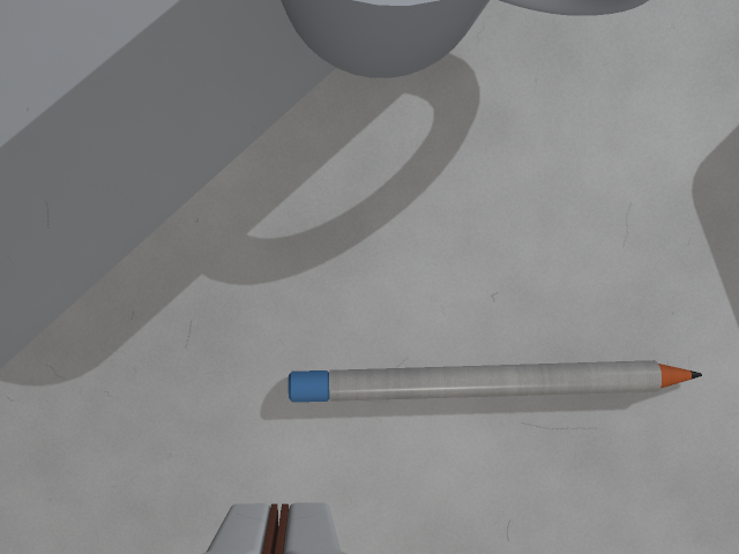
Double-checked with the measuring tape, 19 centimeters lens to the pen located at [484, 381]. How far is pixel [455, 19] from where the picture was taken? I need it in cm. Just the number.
13.5
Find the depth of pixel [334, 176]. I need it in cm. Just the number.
19.1
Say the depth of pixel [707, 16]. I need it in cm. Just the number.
18.8
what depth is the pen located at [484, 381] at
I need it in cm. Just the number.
19
